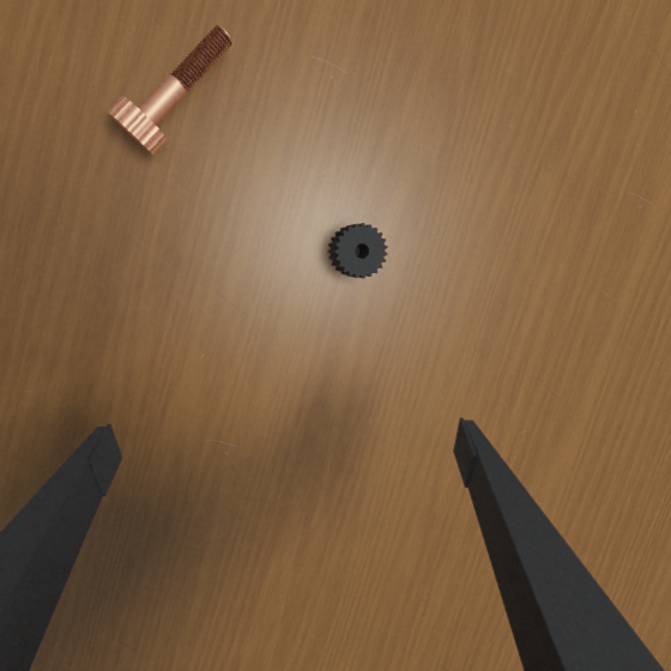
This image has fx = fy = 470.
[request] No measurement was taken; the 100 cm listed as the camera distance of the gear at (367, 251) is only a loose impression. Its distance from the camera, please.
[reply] approx. 19.2 cm
